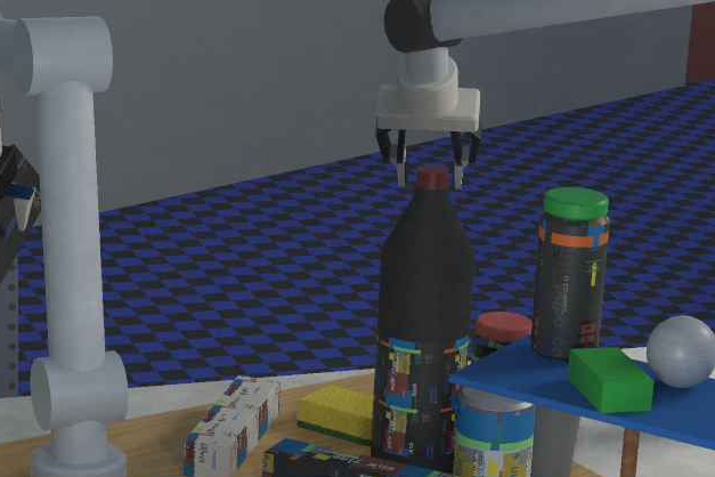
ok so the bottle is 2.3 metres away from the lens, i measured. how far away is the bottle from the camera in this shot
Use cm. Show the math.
Depth ≈ 230.0 cm (as stated)
There's nothing to calculate: the depth is 230.0 cm.
